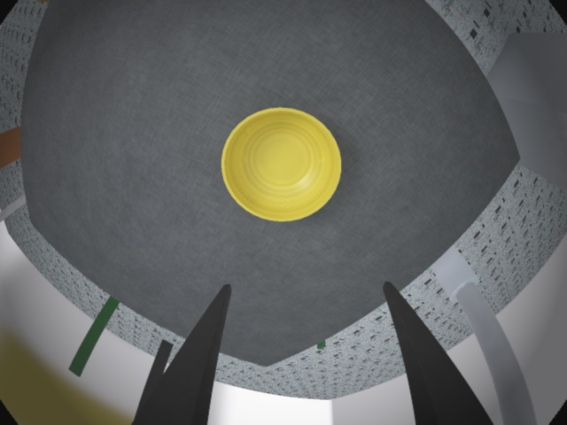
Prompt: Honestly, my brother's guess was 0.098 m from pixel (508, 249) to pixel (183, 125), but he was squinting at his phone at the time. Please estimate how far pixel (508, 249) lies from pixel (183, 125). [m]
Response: 2.727 m

